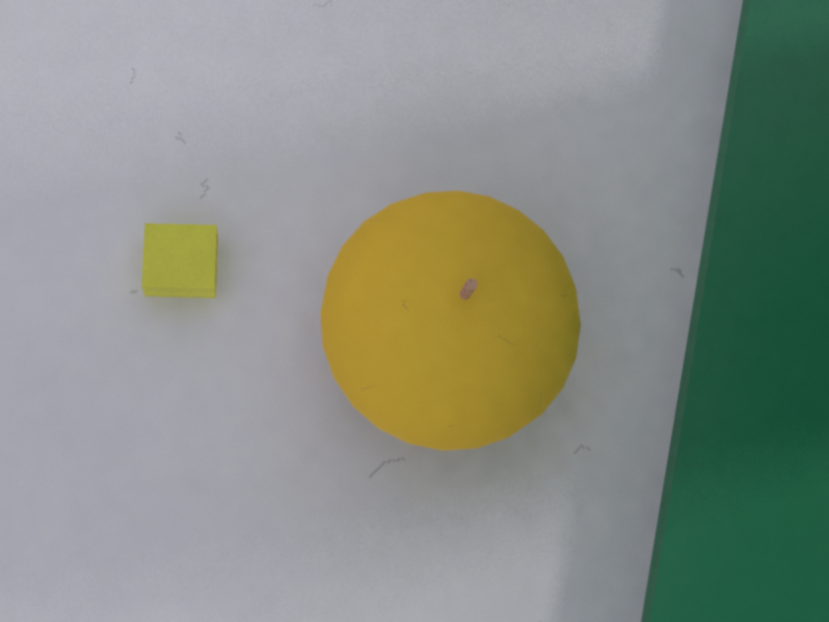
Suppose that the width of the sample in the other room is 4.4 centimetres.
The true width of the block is 1.9 centimetres.
